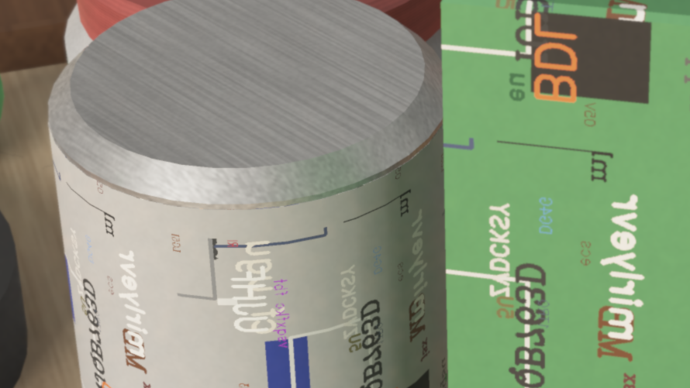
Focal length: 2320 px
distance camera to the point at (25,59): 624 mm
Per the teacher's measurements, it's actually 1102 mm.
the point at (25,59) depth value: 1102 mm
